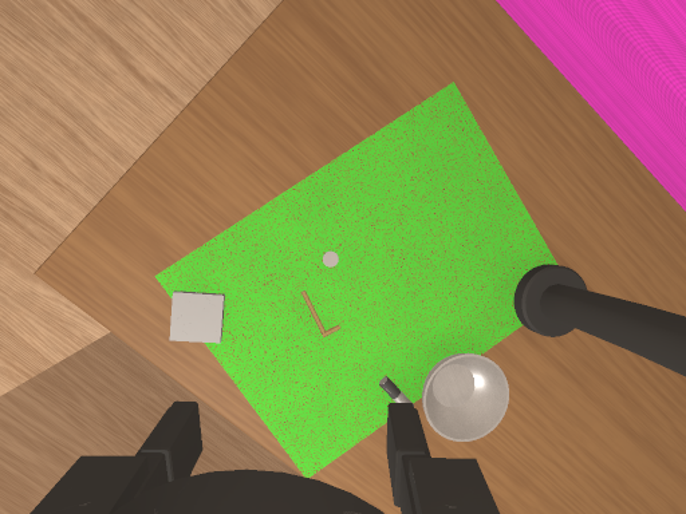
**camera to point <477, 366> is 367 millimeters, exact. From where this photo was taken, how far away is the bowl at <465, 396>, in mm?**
The depth is 375 millimeters.

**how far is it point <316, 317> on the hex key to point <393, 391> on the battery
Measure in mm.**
I get 99 millimeters.

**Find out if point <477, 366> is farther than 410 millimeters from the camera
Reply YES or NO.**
NO

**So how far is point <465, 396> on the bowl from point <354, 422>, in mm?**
Straight line: 111 millimeters.

